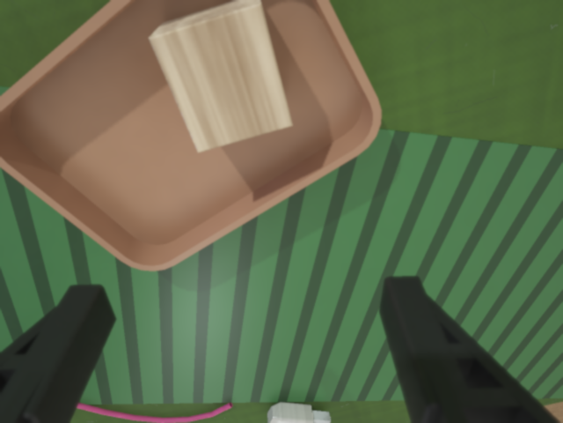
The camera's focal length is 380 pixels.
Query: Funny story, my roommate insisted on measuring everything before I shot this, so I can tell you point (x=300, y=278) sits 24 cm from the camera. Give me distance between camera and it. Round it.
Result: 24 cm, as you mentioned.
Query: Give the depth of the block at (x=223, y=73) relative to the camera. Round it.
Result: That's 13 cm.
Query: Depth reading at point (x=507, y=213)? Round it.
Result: That's 23 cm.
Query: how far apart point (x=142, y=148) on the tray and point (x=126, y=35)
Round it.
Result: I get 5 cm.
